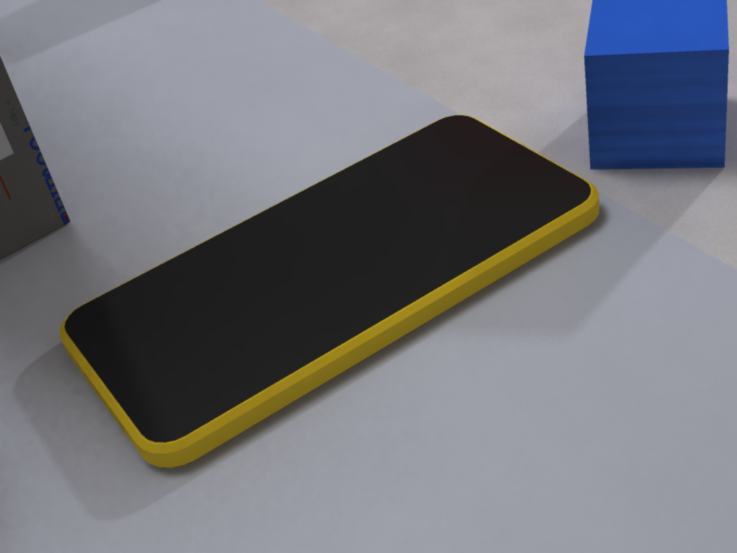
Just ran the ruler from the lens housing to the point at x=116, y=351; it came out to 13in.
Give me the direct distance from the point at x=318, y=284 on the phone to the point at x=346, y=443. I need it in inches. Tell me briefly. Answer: Straight line: 2in.
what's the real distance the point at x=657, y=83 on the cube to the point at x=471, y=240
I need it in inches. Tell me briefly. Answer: I get 3in.
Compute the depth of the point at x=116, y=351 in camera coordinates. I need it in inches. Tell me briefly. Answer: No need to estimate: it's 13in.
